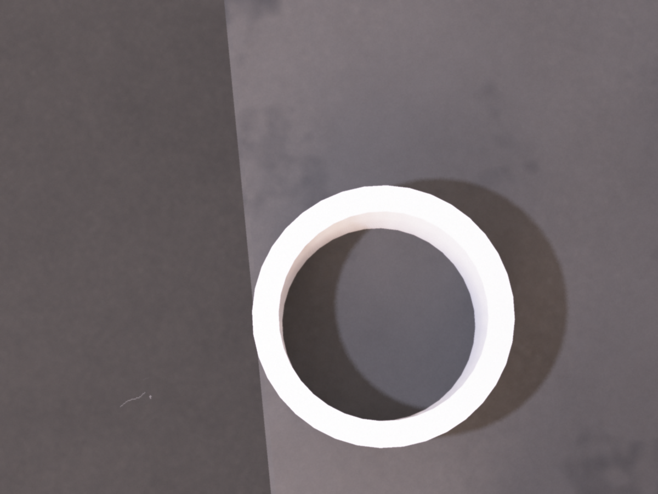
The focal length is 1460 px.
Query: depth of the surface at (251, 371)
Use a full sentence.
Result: In camera coordinates, the surface at (251, 371) has a depth of 46.9 inches.
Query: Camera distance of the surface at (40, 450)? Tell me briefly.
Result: The scene depth at the surface at (40, 450) is 46.6 inches.
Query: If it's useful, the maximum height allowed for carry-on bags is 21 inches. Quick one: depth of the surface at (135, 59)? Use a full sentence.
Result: The camera sees the surface at (135, 59) at a depth of 48.1 inches.
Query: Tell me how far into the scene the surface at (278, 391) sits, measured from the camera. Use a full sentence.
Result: Seen from the camera, the surface at (278, 391) lies at a depth of 20.6 inches.
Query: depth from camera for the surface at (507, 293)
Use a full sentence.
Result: The z-distance from the camera to the surface at (507, 293) is 20.8 inches.
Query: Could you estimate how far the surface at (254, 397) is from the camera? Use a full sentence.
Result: Relative to the camera, the surface at (254, 397) sits at a depth of 46.8 inches.
